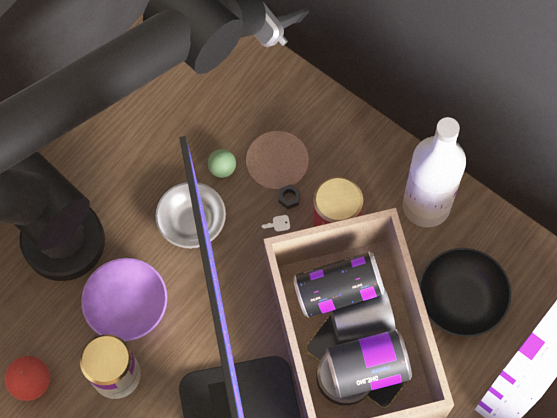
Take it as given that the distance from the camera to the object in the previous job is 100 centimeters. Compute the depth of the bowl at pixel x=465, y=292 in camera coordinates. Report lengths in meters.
roughly 1.83 metres
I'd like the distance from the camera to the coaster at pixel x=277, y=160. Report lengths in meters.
roughly 1.91 metres
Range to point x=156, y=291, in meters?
roughly 1.83 metres
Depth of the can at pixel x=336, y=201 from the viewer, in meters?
roughly 1.77 metres
